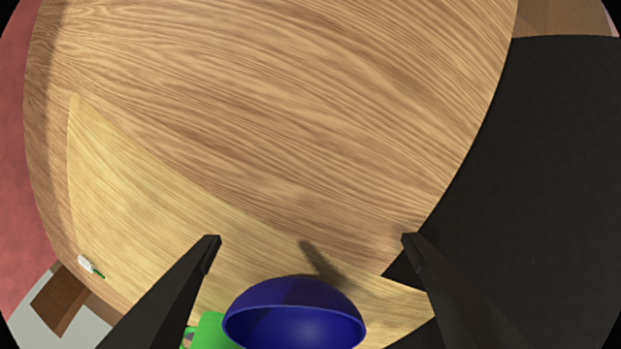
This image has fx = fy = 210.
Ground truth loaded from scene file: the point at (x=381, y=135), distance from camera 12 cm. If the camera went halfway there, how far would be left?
It works out to 6 cm.
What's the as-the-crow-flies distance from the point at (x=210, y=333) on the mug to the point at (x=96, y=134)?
Straight line: 22.4 cm.
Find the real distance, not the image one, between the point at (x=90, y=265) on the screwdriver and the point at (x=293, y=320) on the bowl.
I get 31.2 cm.
